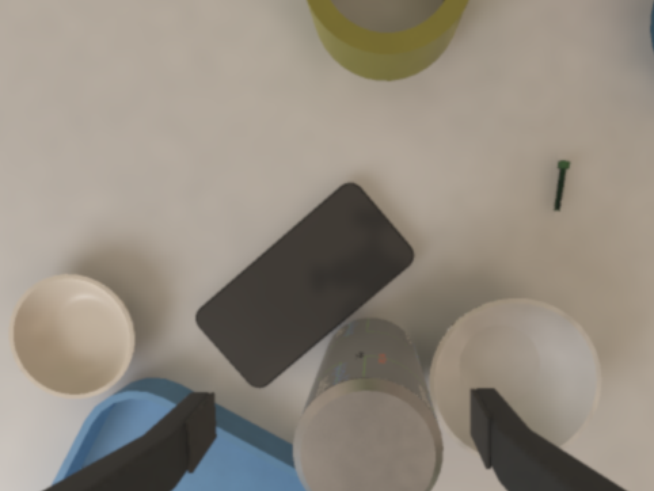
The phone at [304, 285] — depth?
~29.8 cm
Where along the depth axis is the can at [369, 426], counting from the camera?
~18.2 cm
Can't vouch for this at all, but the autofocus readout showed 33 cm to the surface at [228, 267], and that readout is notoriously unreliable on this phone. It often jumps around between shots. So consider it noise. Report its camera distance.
~31.2 cm
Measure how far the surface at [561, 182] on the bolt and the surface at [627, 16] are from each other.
~11.8 cm
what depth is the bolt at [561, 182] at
~27.6 cm
